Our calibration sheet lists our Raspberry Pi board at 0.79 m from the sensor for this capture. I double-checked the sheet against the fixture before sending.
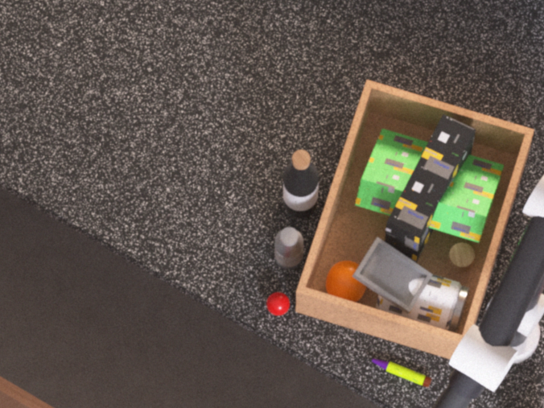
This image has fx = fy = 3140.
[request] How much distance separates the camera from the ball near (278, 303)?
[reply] About 5.35 m.
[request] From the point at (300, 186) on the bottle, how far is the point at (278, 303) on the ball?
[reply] About 0.21 m.
